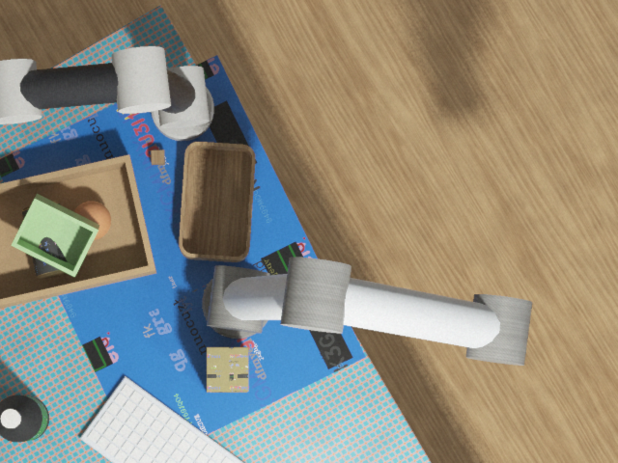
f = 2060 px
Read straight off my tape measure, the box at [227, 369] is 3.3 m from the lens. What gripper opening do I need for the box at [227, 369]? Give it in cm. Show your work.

Depth = 330.0 cm (as stated)
Edge pixels: (207, 369), (247, 369)
Size in the image = 247 − 207 = 40 px
True size = depth × size in the image / focal length = 330.0 × 40 / 2060 = 6.4 cm
